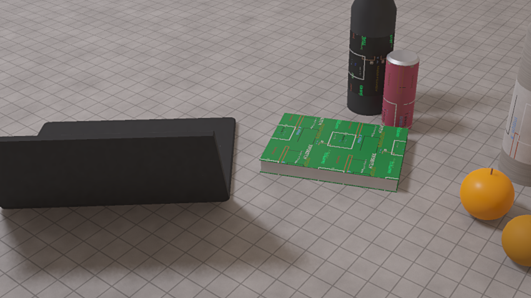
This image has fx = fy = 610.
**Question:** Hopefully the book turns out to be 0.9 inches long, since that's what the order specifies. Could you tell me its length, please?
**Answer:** 8.4 inches

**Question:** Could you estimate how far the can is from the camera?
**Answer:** 38.7 inches

